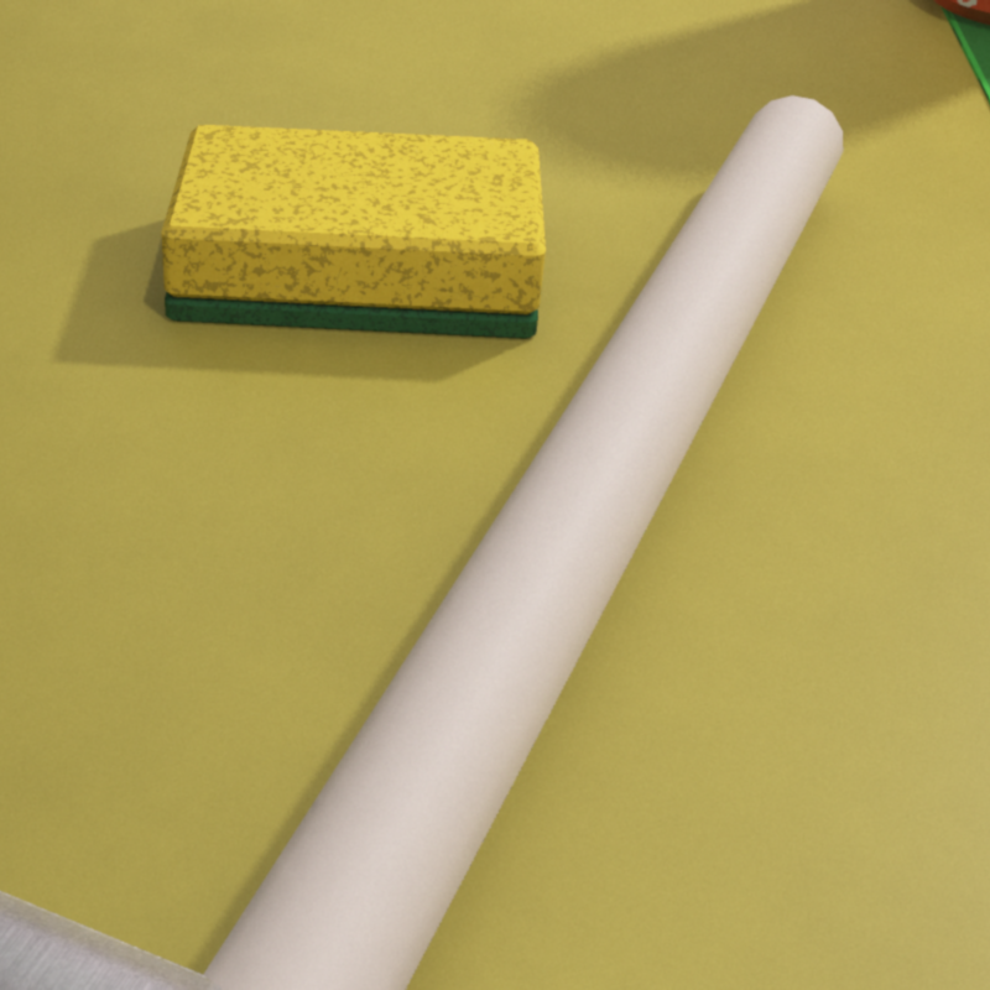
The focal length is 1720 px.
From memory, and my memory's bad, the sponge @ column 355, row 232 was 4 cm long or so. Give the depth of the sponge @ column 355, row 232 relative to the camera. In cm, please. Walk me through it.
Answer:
Physical span ~ 8.4 cm
Edges: (165, 221), (543, 240)
Span in pixels = sqrt((543 - 165)**2 + (240 - 221)**2) = 378 px
Depth = focal length * physical span / span in pixels = 1720 * 8.4 / 378 = 38.2 cm
